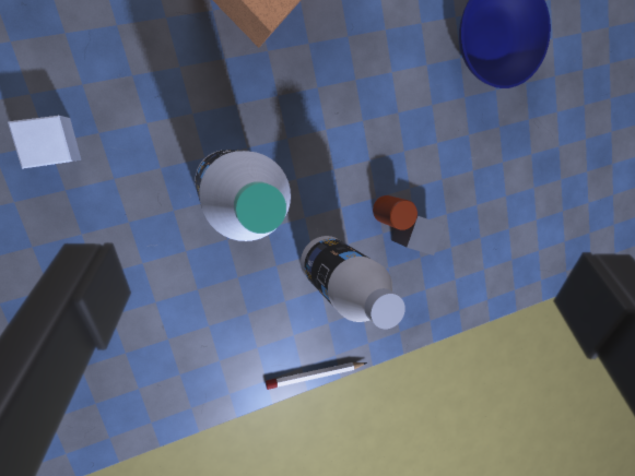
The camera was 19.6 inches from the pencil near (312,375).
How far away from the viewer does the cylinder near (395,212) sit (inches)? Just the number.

17.6

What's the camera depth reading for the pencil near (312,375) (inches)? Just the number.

19.6

